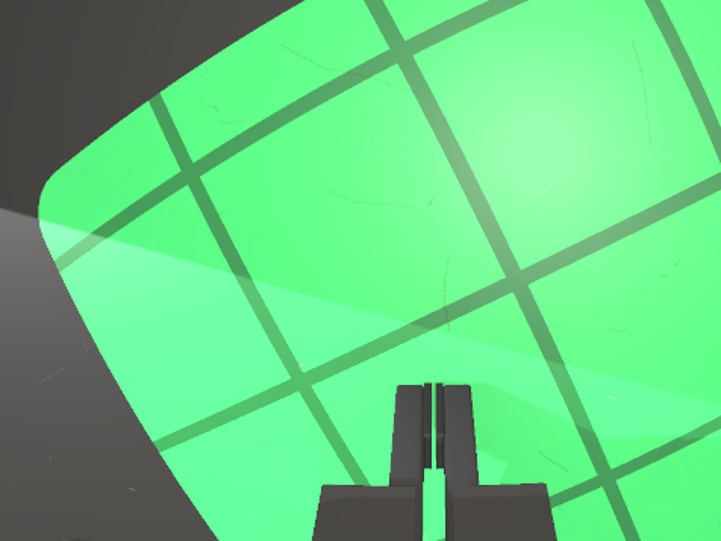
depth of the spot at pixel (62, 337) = 0.14 m.
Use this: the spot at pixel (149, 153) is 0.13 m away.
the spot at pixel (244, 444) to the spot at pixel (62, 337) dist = 0.06 m.
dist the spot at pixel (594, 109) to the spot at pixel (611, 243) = 0.03 m.
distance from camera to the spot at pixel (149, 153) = 0.13 m.
